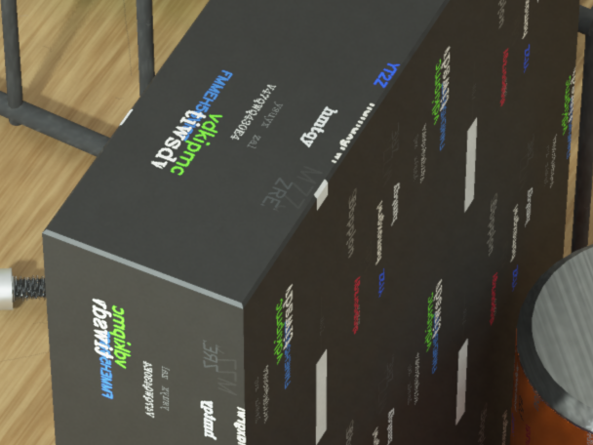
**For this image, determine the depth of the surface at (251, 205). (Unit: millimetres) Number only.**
1041

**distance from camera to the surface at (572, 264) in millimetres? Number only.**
1223

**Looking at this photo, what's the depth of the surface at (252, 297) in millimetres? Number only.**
1024

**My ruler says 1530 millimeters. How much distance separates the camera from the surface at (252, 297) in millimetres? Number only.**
1530

